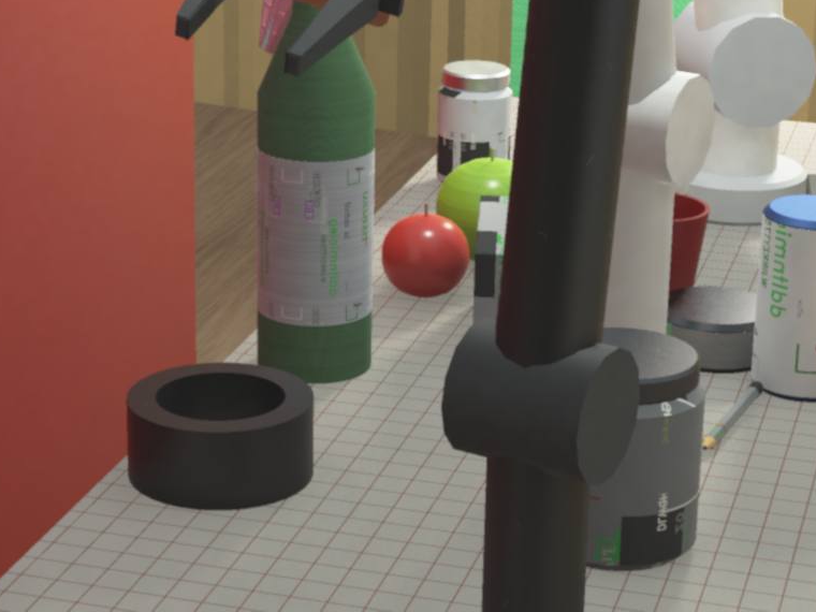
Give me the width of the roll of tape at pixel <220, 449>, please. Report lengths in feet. 0.3 ft
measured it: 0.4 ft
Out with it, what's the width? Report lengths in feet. 0.4 ft
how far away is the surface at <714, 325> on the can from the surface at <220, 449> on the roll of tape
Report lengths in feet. 1.4 ft
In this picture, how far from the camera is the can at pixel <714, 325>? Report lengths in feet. 5.5 ft
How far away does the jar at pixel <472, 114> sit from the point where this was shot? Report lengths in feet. 6.9 ft
